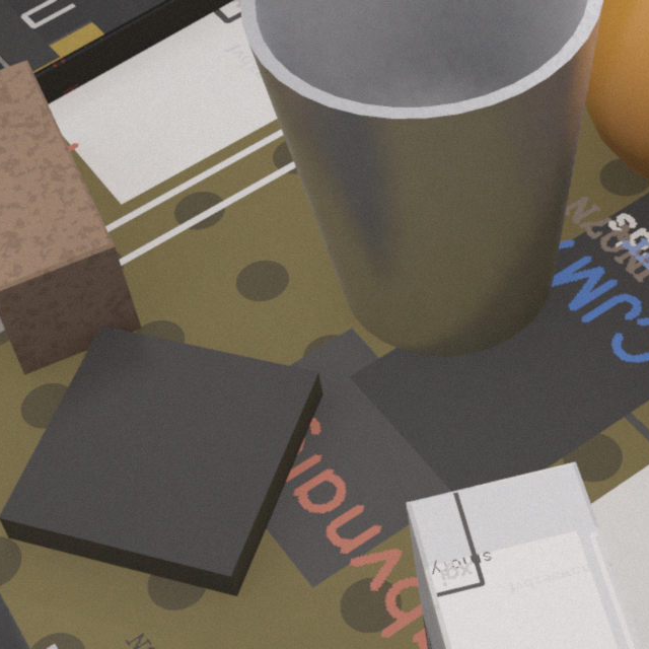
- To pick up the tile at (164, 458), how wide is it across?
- Around 5.7 centimetres.
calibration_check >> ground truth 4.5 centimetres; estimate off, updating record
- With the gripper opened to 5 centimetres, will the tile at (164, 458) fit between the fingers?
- Yes.
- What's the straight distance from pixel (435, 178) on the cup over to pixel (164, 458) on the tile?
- Around 7.3 centimetres.
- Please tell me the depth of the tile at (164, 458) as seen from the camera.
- Around 30 centimetres.
